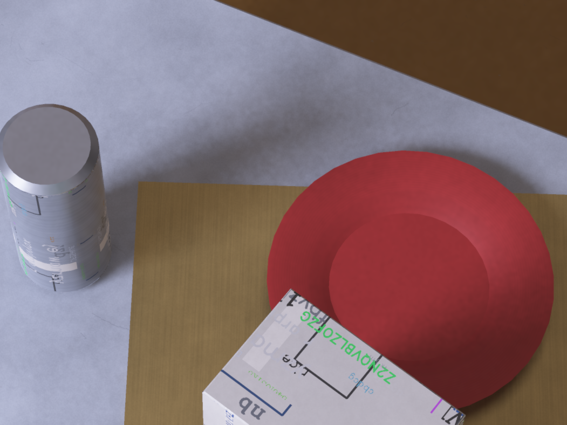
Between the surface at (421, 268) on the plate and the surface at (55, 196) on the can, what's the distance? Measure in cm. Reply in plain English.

Looks like 23 cm.

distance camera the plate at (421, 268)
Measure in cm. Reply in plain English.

About 115 cm from the camera.

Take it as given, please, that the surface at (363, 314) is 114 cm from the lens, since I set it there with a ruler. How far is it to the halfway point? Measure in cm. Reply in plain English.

It works out to 57 cm.

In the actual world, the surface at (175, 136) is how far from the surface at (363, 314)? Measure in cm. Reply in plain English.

I get 16 cm.

